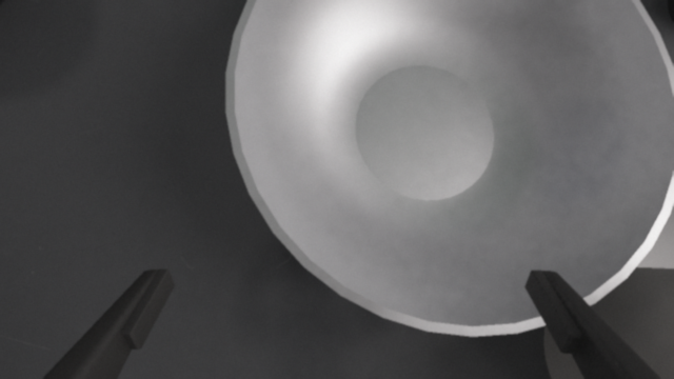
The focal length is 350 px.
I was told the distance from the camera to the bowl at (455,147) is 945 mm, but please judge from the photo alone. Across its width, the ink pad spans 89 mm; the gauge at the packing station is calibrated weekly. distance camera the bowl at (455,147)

172 mm

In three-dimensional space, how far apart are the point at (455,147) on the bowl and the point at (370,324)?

93 mm

